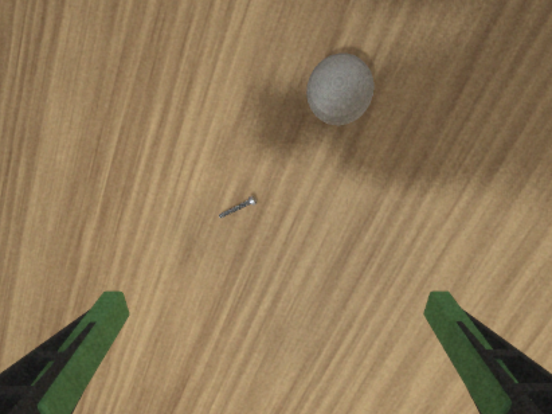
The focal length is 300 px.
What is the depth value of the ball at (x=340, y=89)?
16.4 cm.

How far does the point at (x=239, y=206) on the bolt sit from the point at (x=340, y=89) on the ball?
10.7 cm.

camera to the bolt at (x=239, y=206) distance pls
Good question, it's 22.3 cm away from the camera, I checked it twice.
22.3 cm.

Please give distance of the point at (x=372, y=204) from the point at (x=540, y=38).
13.2 cm.

